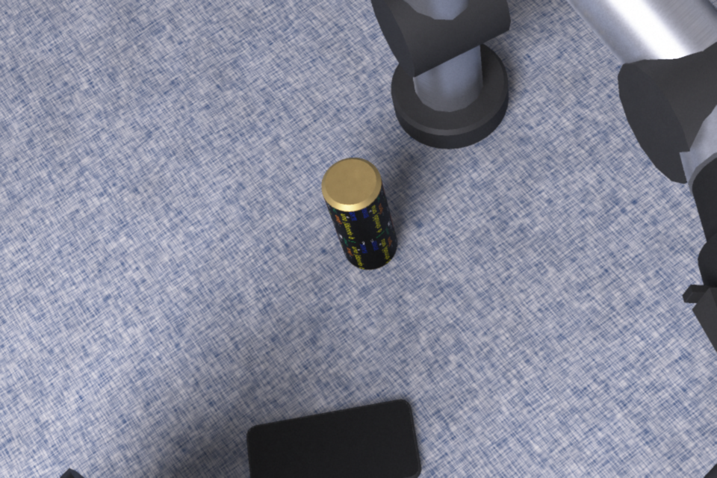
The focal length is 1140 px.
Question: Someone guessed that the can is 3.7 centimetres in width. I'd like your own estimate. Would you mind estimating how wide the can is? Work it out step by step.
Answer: Depth ≈ 101.1 cm
Endpoints: (332, 221), (387, 206)
Apparent size = √((387 − 332)² + (221 − 206)²) = 57 px
Real size = depth × apparent size / focal length = 101.1 × 57 / 1140 = 5.1 cm
